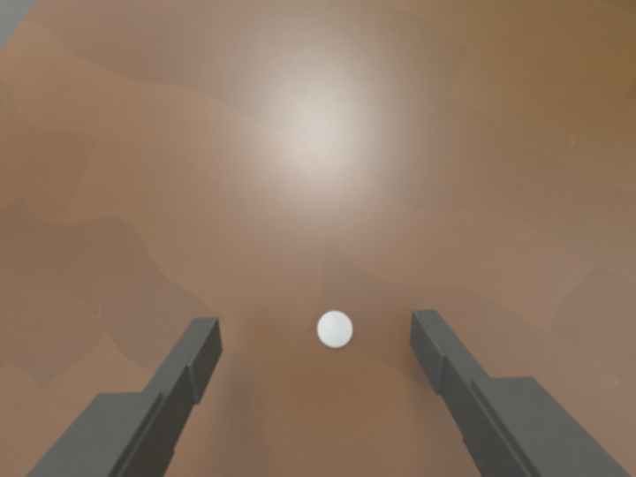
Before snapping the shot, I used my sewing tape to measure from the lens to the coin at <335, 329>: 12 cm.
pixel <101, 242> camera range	14 cm.
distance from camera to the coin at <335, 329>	12 cm.
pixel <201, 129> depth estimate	14.7 cm.
